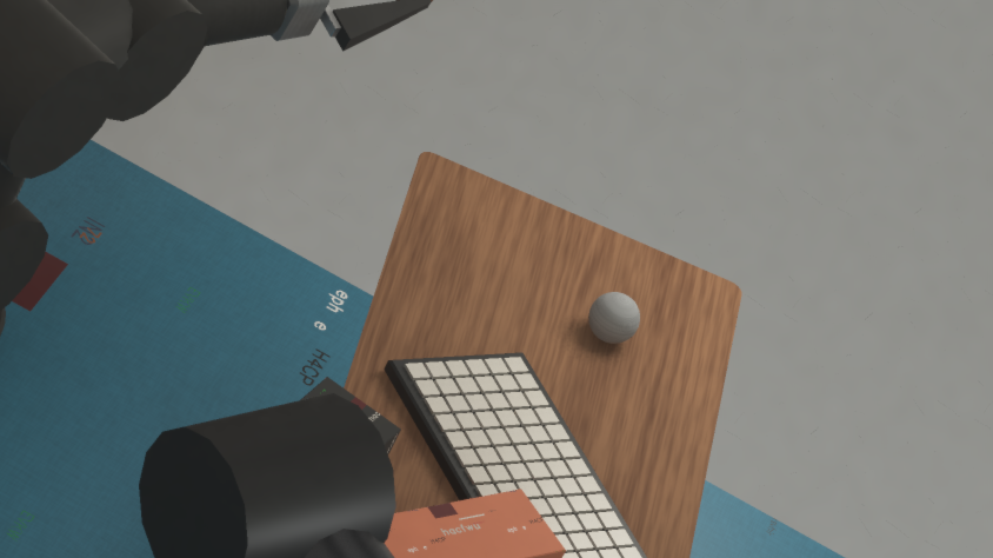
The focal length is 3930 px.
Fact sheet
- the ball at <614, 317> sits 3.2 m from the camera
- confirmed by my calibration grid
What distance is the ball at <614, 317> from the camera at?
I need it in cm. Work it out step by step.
Distance from the camera = 320.0 cm, as given
There's nothing to calculate: the depth is 320.0 cm.
